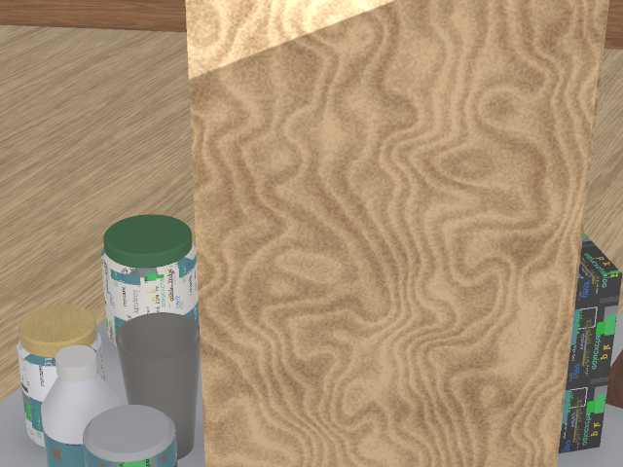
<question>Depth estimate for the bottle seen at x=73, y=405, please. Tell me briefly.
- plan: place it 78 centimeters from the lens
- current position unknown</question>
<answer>It's 99.2 centimeters away.</answer>
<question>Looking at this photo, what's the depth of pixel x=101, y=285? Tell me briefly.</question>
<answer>It's roughly 273.8 centimeters from the lens.</answer>
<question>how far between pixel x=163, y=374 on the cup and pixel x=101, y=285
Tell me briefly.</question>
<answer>I'd say 170 centimeters.</answer>
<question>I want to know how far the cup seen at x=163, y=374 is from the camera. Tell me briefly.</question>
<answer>That's 106.7 centimeters.</answer>
